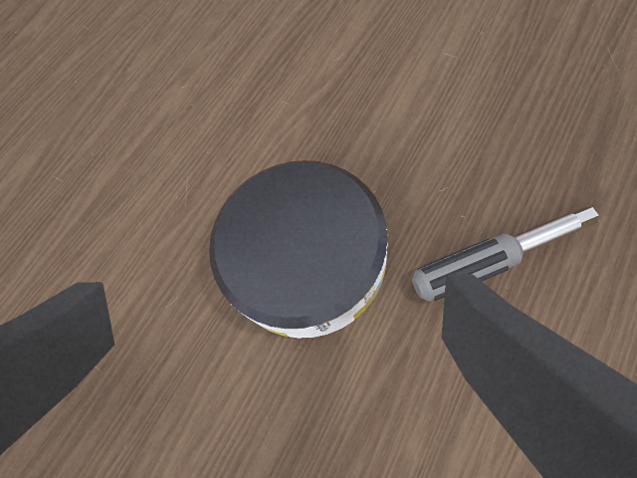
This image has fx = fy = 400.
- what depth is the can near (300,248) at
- About 180 millimetres from the camera.
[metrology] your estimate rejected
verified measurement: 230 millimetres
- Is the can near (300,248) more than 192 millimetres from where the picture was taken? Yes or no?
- Yes
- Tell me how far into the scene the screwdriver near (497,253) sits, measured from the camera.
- Depth: 237 millimetres.
